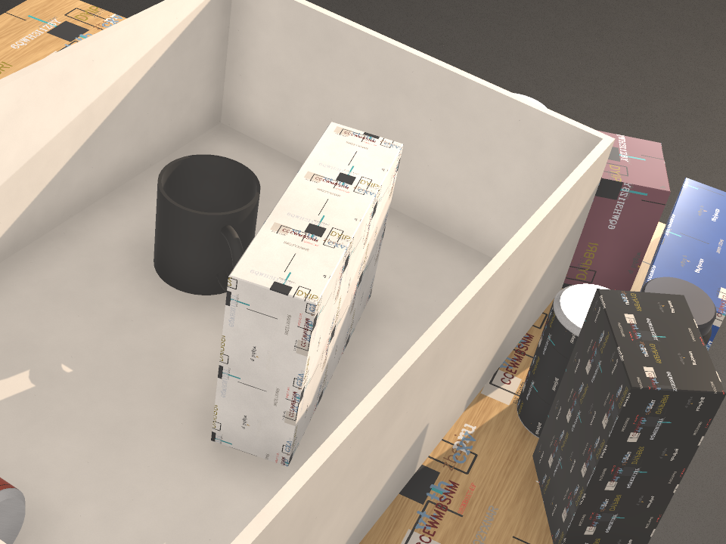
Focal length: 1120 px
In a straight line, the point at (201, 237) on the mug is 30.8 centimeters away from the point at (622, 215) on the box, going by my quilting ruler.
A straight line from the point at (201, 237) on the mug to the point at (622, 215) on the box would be 30.8 centimeters long.
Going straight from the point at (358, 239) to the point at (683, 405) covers 21.4 centimeters.
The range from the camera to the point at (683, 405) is 59.6 centimeters.
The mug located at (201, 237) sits 77 centimeters from the camera.
